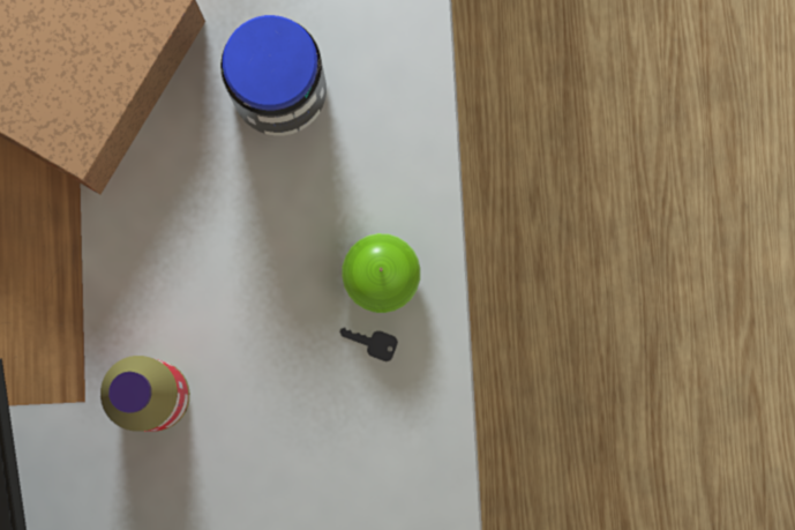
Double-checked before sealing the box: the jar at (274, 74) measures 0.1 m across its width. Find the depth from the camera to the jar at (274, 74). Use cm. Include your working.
True size = 10.0 cm, as given
Opposite edges: (227, 90), (321, 59)
Size in the image = √((321 - 227)² + (90 - 59)²) = 99 px
Focal length ≈ 1920 px
Depth = focal length · true size / size in the image = 1920 · 10.0 / 99 = 193.9 cm
